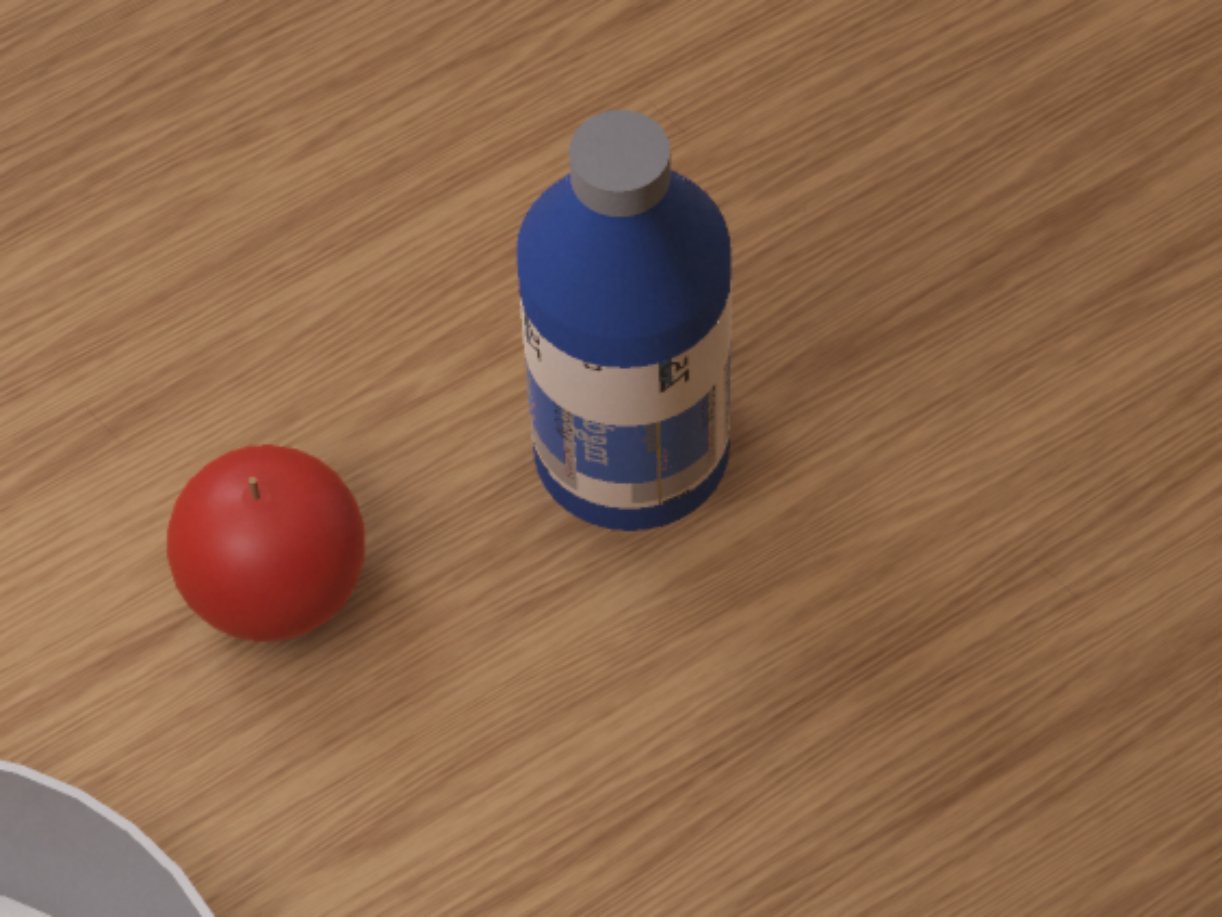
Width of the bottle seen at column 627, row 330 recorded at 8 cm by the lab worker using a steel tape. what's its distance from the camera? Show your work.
Real size ≈ 8.0 cm (given)
Edge pixels: (523, 320), (729, 320)
Apparent size = 729 − 523 = 206 px
Focal length ≈ 3500 px
Distance from the camera = focal length × real size ÷ apparent size = 3500 × 8.0 ÷ 206 = 135.9 cm
